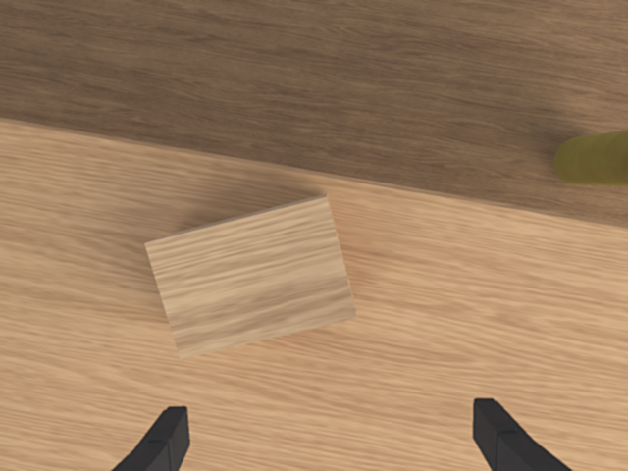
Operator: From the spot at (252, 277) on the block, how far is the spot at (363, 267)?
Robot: around 5.9 cm
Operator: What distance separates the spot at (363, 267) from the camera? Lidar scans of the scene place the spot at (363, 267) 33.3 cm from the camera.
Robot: 33.3 cm
